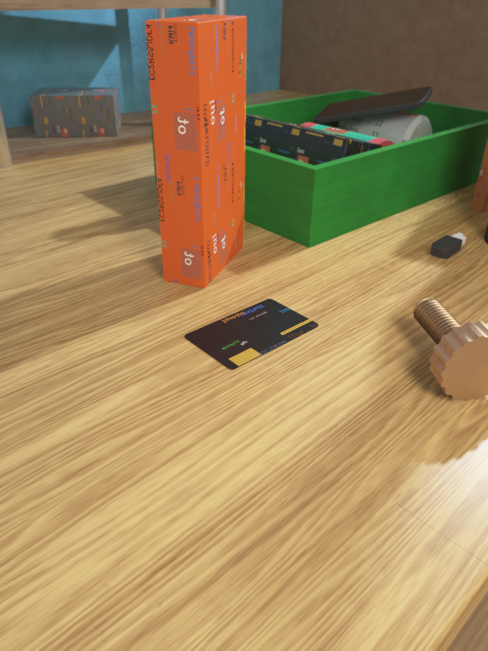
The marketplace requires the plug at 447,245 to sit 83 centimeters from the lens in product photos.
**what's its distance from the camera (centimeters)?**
Approximately 50.8 centimeters.

